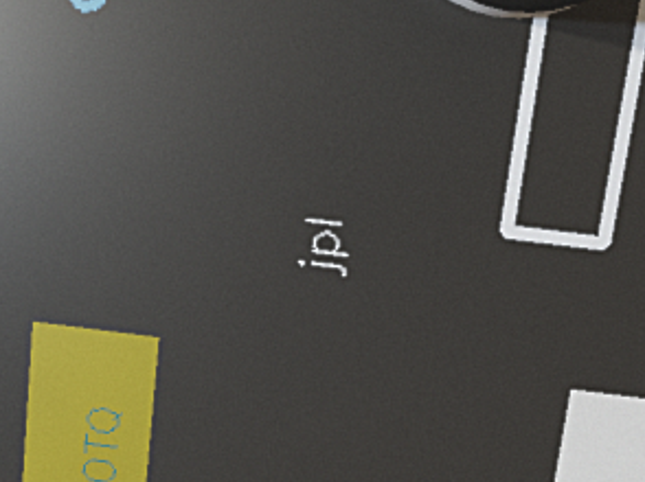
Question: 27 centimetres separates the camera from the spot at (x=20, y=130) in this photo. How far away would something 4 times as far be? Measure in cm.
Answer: 108 centimetres.

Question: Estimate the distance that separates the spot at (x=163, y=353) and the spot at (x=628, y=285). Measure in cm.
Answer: 14.9 centimetres.

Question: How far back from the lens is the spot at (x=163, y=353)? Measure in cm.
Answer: 28 centimetres.

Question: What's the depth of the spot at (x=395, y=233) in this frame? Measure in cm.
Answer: 27.1 centimetres.

